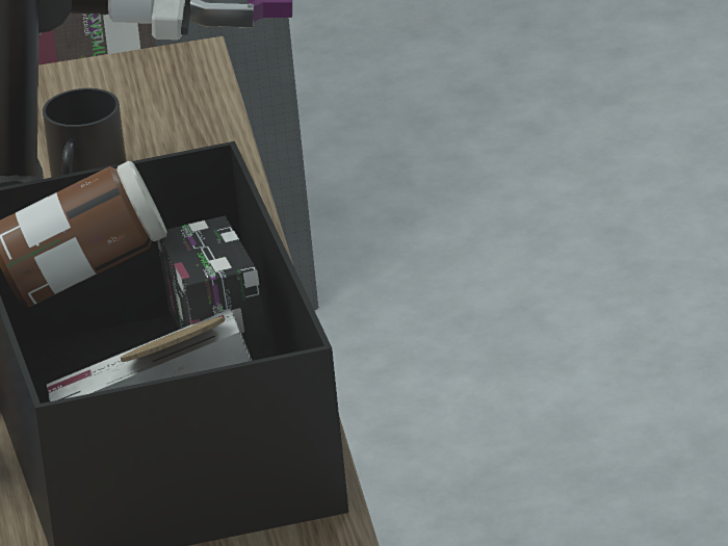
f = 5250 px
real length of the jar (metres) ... 0.15
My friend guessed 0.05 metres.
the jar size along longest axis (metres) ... 0.15
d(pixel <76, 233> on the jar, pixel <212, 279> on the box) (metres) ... 0.14
